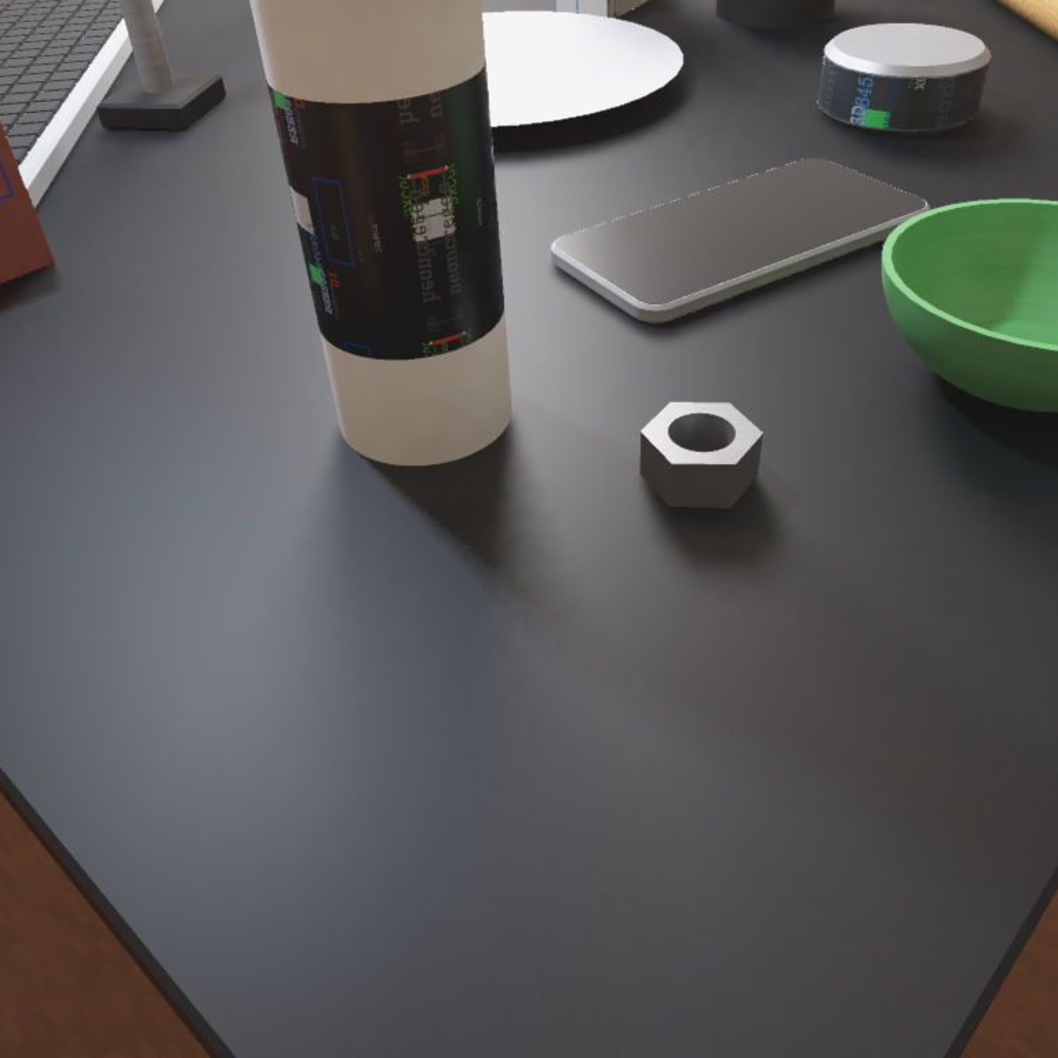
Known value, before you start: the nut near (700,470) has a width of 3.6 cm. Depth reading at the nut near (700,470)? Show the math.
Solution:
Actual size = 3.6 cm (your figure)
Edges: (641, 452), (760, 457)
Size in pixels = sqrt((760 - 641)**2 + (457 - 452)**2) = 119 px
Focal length ~ 1010 px
Depth = focal length * actual size / size in pixels = 1010 * 3.6 / 119 = 30.6 cm
